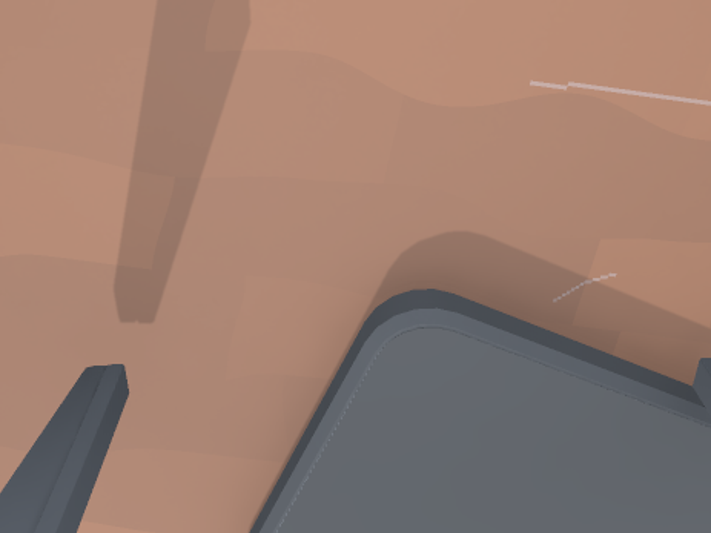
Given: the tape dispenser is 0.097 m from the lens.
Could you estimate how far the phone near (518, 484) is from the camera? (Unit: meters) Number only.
0.119

